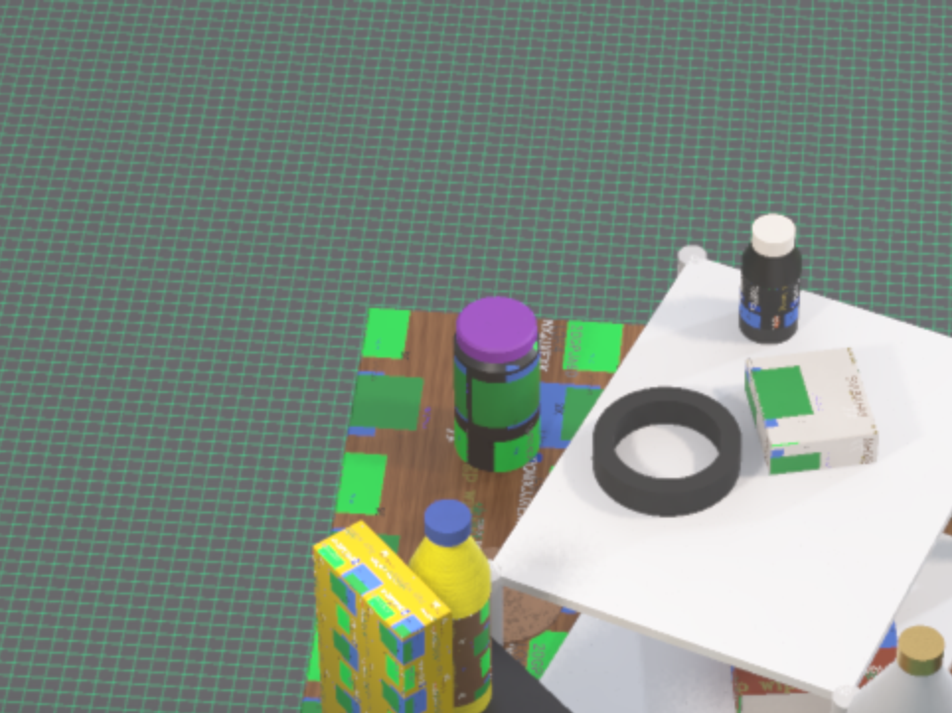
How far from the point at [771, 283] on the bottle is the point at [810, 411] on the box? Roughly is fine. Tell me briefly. Close to 11 centimetres.
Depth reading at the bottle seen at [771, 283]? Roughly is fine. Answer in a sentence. The bottle seen at [771, 283] sits about 293 centimetres away.
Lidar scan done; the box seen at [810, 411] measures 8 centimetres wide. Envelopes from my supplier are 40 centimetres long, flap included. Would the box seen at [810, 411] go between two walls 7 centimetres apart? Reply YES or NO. NO
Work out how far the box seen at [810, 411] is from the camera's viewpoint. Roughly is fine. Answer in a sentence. That's 281 centimetres.
